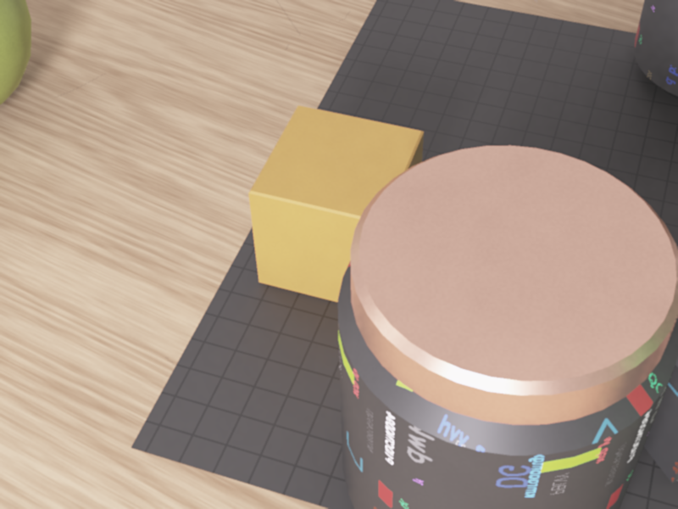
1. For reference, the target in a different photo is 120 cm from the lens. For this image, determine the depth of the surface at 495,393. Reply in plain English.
20.6 cm or so.
